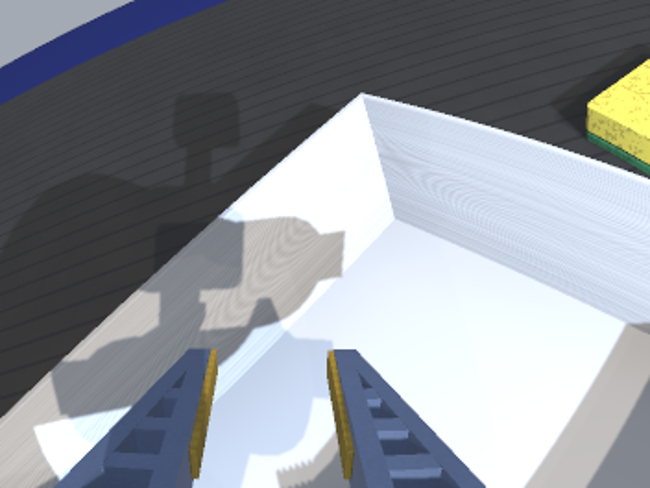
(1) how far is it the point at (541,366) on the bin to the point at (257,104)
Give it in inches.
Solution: 12.1 inches
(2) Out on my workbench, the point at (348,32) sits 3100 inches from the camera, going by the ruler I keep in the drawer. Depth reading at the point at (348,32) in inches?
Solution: 3100 inches can't be right. It looks like about 19.4 inches.
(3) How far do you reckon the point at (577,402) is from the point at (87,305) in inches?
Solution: 11 inches
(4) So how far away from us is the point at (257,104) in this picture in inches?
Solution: 17.4 inches
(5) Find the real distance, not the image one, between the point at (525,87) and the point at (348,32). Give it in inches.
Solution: 7.5 inches
